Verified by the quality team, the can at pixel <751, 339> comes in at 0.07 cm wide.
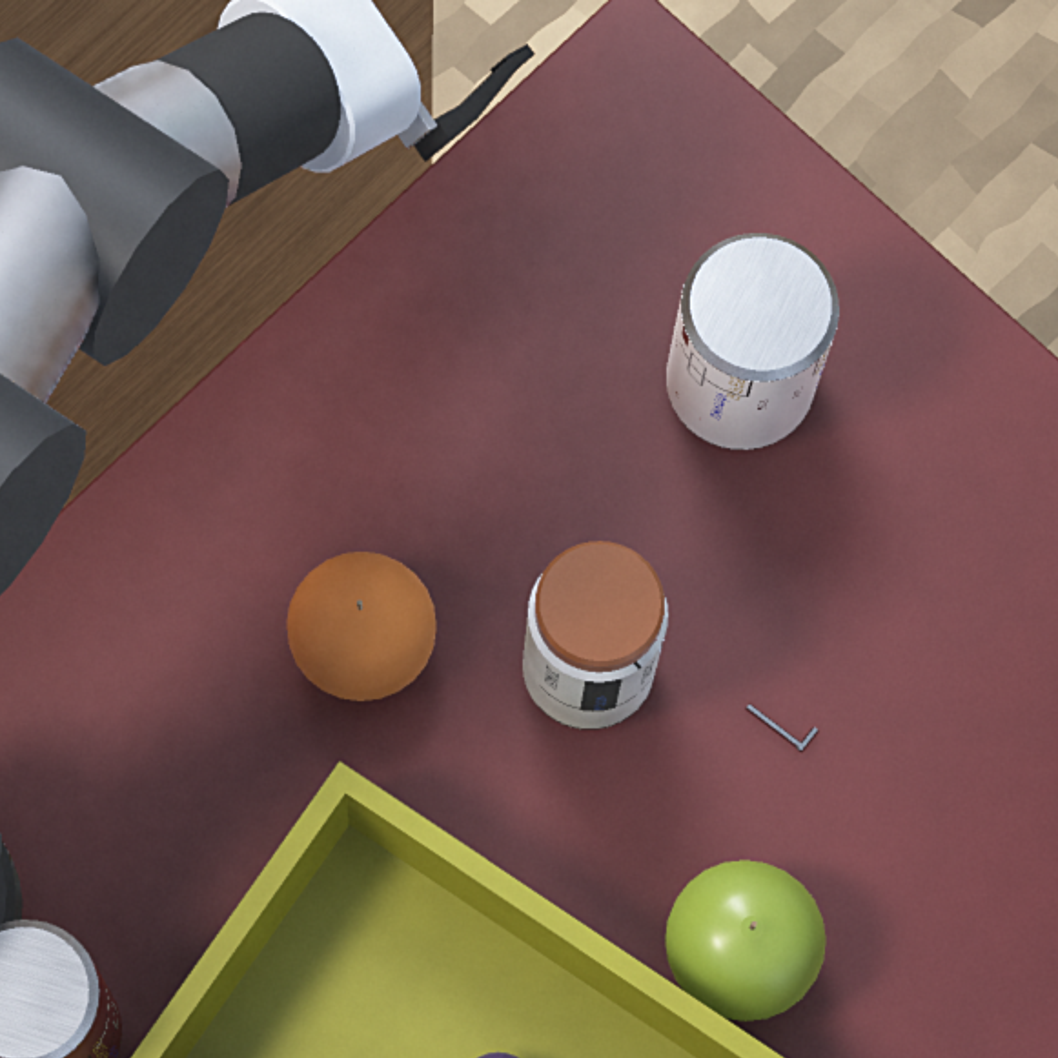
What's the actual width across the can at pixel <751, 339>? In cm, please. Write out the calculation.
0.07 cm can't be right, so I'll go by the picture.
Distance from the camera ≈ 155.1 cm
Opposite edges: (677, 317), (822, 365)
Apparent size = √((822 − 677)² + (365 − 317)²) = 153 px
Focal length ≈ 3330 px
Physical size = distance from the camera × apparent size / focal length = 155.1 × 153 / 3330 = 7.1 cm
